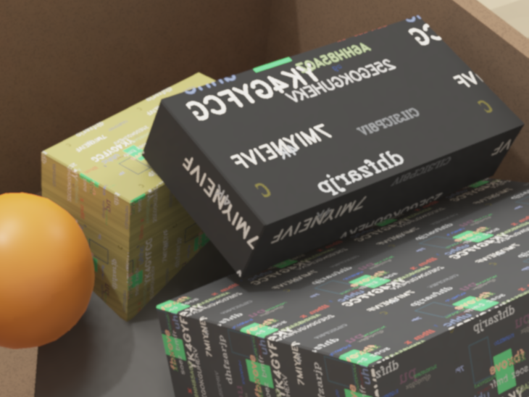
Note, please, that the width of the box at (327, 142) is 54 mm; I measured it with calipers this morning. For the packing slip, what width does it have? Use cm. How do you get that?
Physical size ≈ 5.4 cm (given)
There's nothing to calculate: the width is 5.4 cm.
